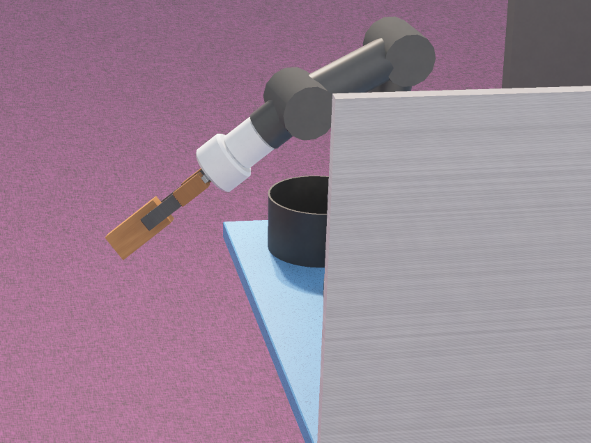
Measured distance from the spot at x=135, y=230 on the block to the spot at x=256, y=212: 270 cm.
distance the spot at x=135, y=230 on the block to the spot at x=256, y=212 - 270 cm
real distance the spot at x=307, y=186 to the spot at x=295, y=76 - 52 cm
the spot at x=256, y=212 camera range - 623 cm
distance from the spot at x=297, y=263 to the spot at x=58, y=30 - 387 cm
